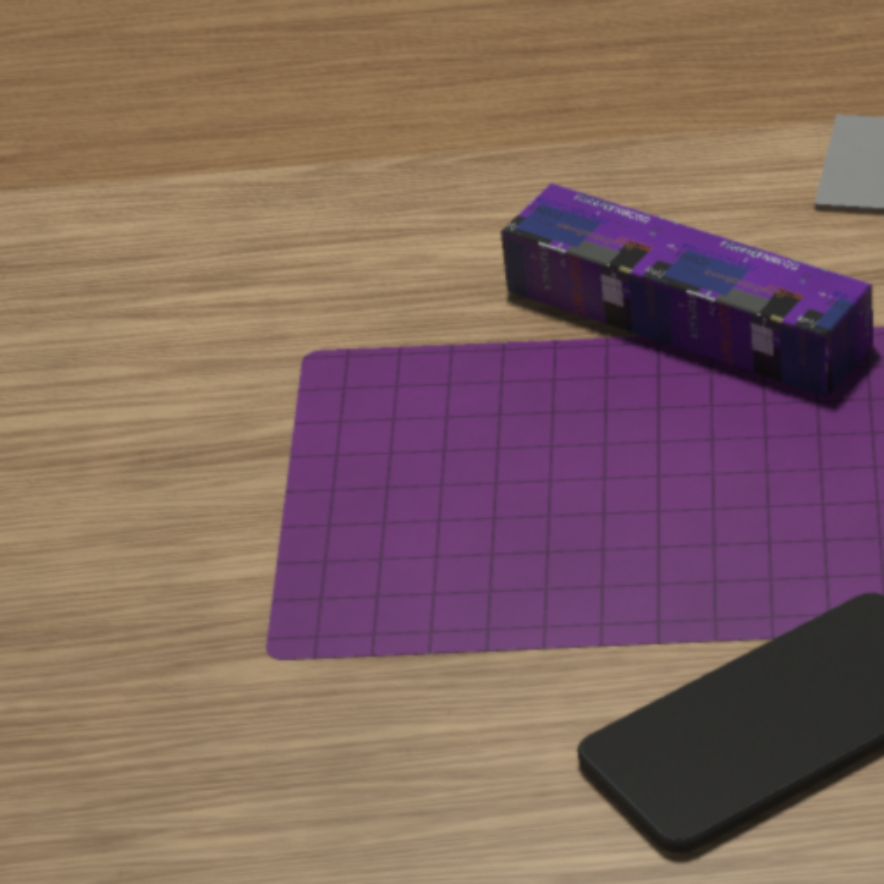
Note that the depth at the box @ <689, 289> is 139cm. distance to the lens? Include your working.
Depth = 139.0 cm (as stated)
So the depth is 139.0 cm.
